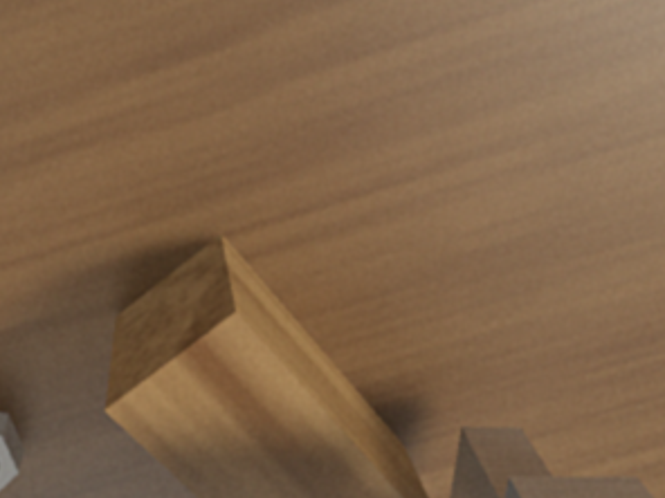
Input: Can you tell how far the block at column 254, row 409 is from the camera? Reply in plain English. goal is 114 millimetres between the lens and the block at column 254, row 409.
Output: Looks like 129 millimetres.
